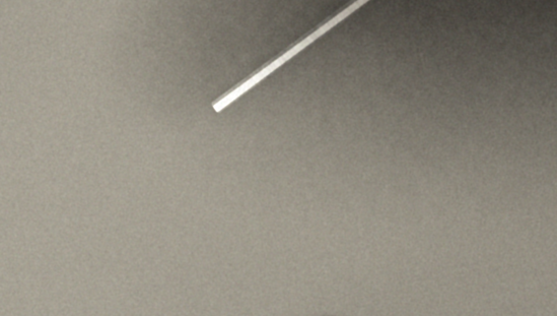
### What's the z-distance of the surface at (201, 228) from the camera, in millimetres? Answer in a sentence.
The camera depth at the surface at (201, 228) is 201 millimetres.

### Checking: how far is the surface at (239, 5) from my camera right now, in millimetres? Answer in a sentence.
The distance from the camera to the surface at (239, 5) is 189 millimetres.

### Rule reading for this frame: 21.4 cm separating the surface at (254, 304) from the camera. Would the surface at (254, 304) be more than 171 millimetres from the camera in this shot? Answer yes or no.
Yes

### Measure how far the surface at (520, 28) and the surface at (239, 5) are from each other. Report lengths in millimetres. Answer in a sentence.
Between the surface at (520, 28) and the surface at (239, 5), the distance is 68 millimetres.

